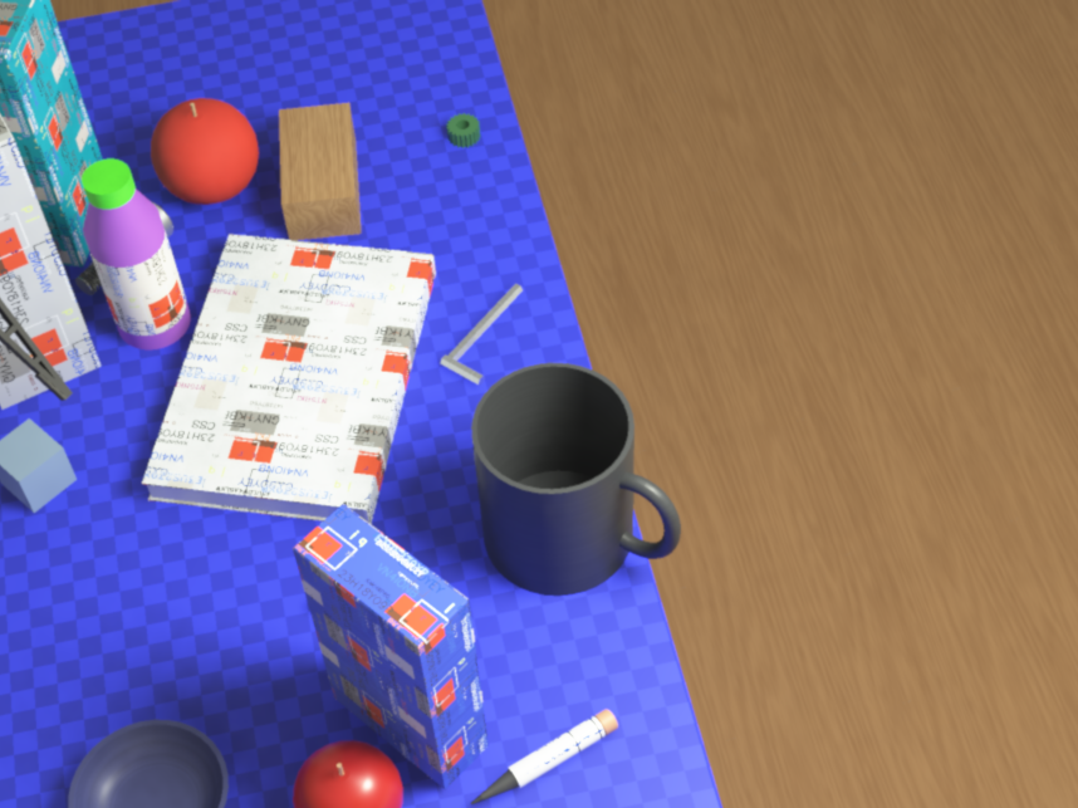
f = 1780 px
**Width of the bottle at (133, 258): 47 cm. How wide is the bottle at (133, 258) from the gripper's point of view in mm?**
I think there's been a mix-up: it looks like 47 mm, not 47 cm.

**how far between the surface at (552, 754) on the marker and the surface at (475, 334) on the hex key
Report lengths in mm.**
Somewhere around 313 mm.

